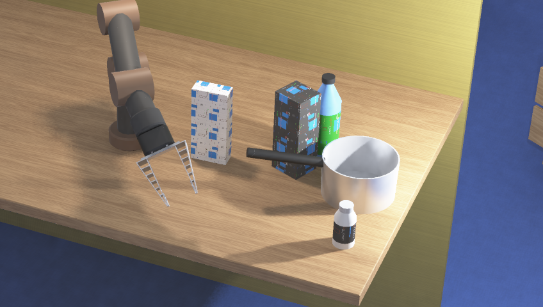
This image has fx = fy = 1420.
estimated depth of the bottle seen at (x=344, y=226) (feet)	9.7
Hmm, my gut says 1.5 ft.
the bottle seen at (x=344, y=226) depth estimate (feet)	9.7
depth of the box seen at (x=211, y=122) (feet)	10.4
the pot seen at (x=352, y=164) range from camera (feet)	10.5
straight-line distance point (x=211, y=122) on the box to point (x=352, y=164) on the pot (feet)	1.1
